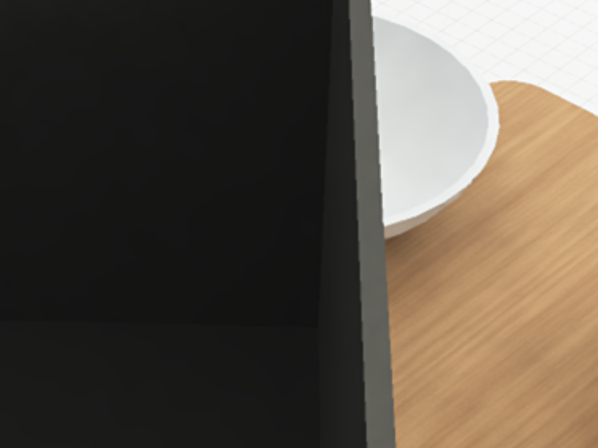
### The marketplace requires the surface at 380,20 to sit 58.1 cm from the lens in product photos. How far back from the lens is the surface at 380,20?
71.1 cm.

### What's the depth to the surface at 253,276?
61.9 cm.

